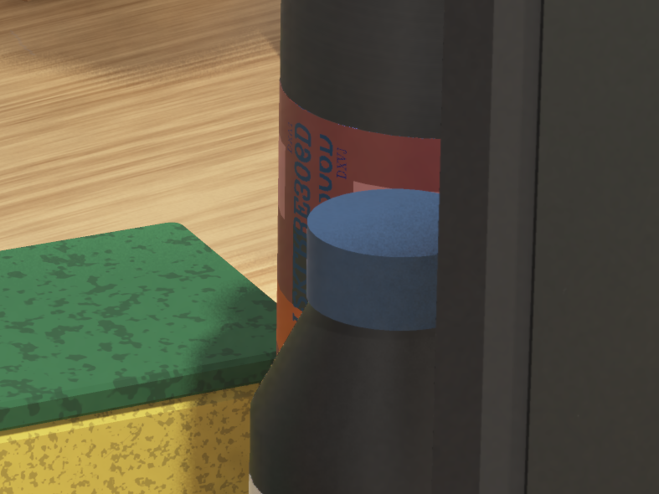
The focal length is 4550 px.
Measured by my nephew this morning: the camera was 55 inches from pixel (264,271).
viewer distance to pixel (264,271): 55 inches
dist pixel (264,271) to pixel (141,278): 6 inches
